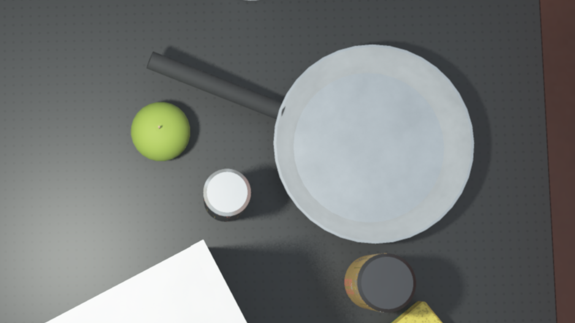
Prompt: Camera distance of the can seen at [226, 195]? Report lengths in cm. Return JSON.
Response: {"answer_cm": 121}

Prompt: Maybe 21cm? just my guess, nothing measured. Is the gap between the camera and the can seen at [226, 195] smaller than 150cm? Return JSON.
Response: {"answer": true}

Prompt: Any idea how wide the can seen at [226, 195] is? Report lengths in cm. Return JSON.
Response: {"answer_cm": 5}

